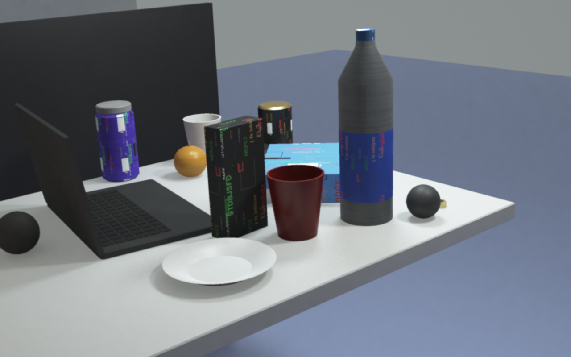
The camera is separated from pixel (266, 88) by 228.6 inches.
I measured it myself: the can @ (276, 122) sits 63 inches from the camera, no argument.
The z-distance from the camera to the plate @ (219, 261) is 43.2 inches.
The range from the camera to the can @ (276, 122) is 63 inches.
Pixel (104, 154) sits 58.3 inches from the camera.
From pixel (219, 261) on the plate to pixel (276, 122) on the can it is 22.2 inches.
